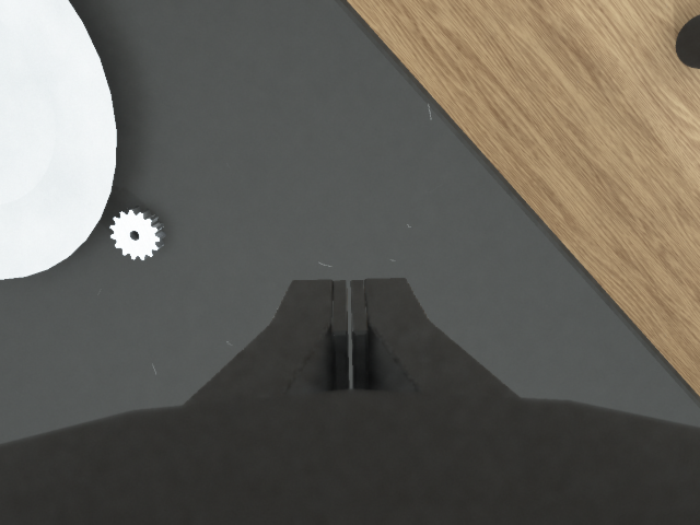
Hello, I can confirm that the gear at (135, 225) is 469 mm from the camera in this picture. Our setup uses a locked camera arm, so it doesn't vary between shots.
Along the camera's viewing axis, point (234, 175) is 451 mm out.
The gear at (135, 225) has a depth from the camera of 469 mm.
